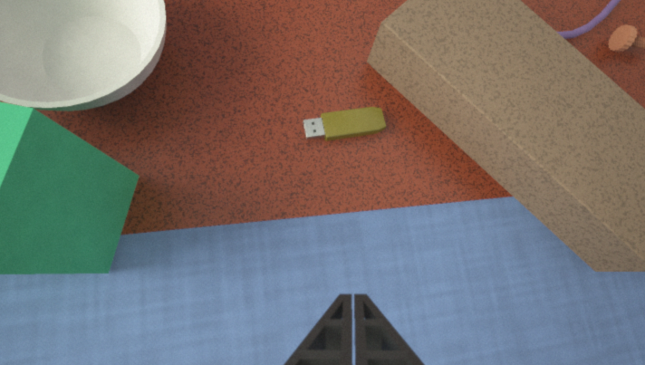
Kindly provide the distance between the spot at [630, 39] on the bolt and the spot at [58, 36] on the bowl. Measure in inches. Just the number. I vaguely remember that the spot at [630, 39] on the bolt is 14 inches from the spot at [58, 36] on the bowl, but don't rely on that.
15.7
